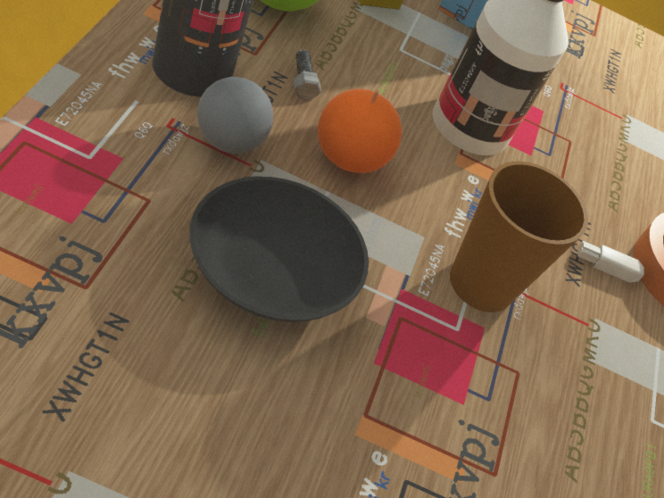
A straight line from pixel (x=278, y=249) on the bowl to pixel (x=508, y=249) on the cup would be 5.9 inches long.
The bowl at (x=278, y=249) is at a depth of 23.2 inches.
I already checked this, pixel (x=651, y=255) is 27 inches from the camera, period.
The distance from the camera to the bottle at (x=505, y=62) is 26.2 inches.
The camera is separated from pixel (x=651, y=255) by 27 inches.
